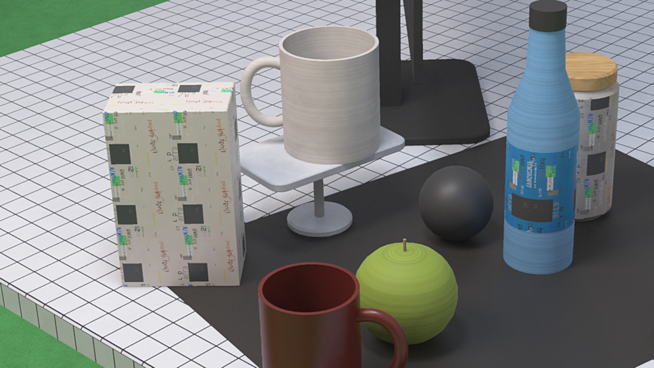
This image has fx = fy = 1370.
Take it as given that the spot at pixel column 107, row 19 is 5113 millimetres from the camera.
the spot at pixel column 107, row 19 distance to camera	5113 millimetres
